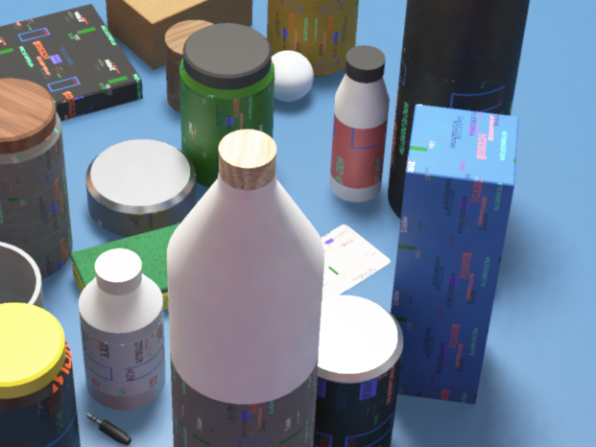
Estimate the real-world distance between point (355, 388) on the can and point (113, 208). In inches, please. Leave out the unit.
11.6
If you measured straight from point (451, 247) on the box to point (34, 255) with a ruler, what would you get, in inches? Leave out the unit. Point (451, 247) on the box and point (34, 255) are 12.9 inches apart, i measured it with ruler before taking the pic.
12.9
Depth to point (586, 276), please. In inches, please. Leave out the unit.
45.8
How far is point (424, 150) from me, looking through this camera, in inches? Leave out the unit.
37.1
